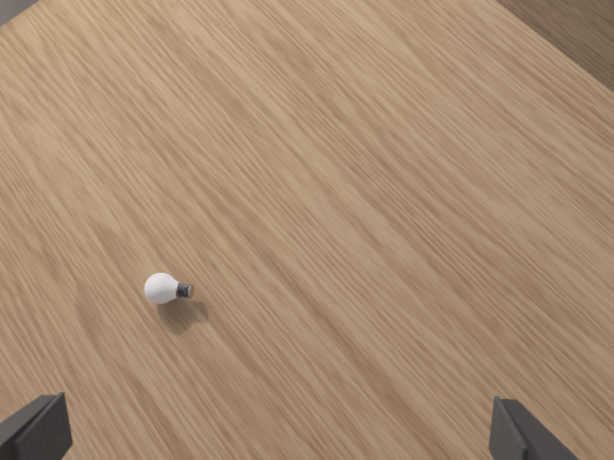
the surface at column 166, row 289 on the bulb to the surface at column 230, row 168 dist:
12.6 cm
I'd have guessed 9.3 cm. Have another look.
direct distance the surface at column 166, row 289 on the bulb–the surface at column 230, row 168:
12.6 cm
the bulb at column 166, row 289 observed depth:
39.6 cm
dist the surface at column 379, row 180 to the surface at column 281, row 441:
23.4 cm
